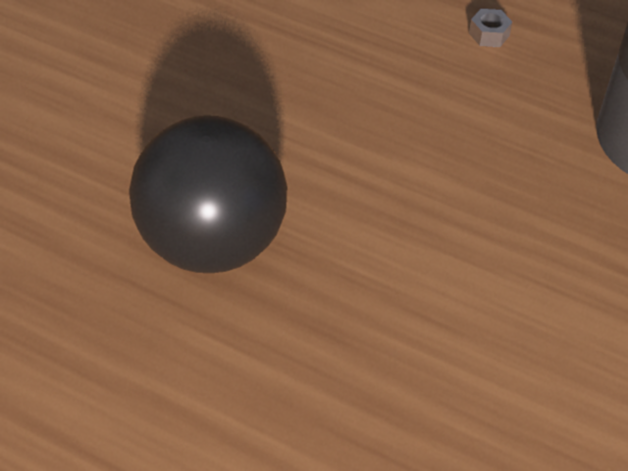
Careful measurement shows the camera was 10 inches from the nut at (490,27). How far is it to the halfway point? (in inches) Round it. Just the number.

5

